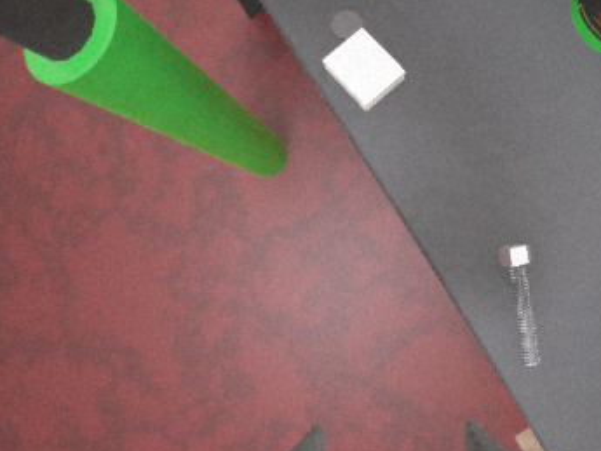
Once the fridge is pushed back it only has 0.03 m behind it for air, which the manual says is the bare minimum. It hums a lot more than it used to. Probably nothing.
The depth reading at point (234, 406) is 1.08 m.
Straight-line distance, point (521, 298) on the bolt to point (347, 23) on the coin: 0.22 m.
